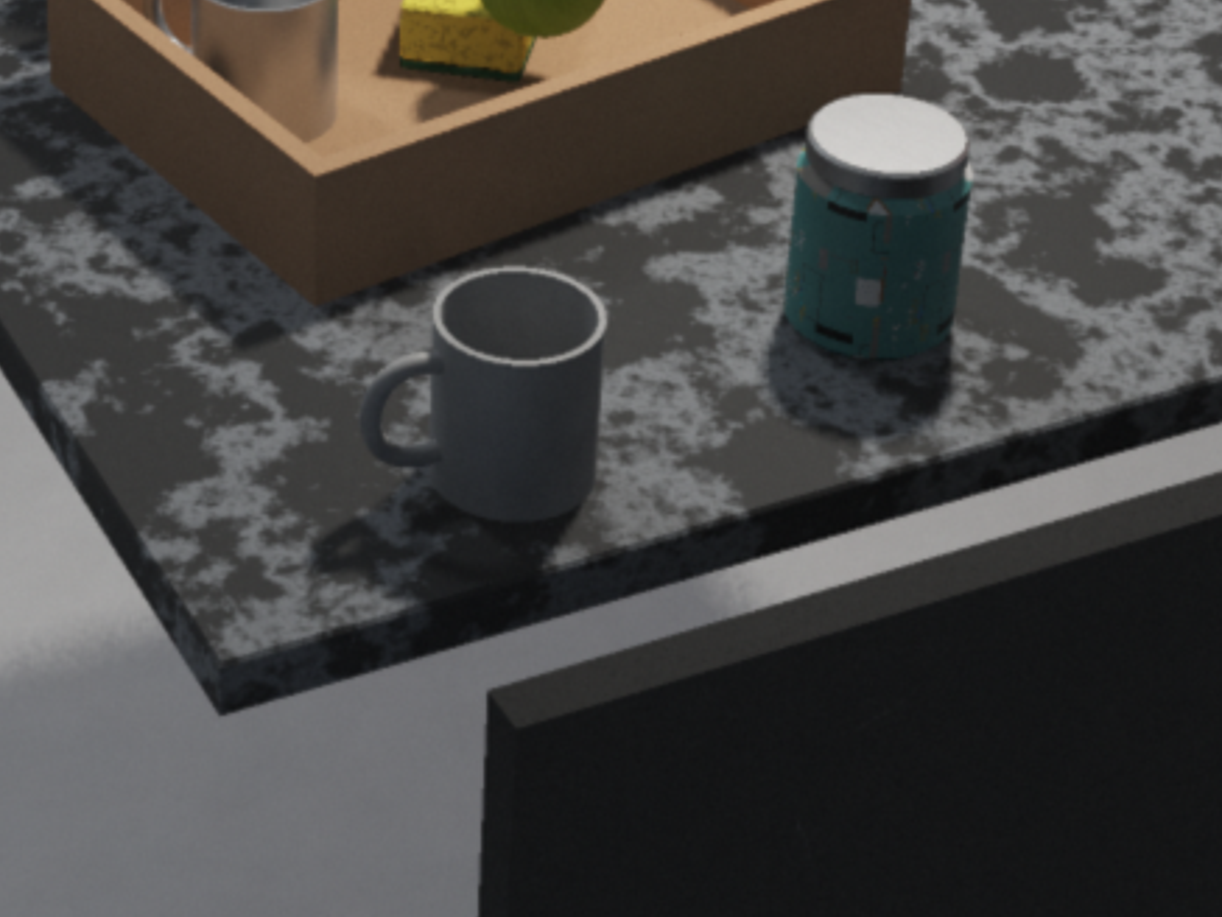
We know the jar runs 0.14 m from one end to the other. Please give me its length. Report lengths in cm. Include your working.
Real span ≈ 14.0 cm (from the question)
Answer: 14.0 cm
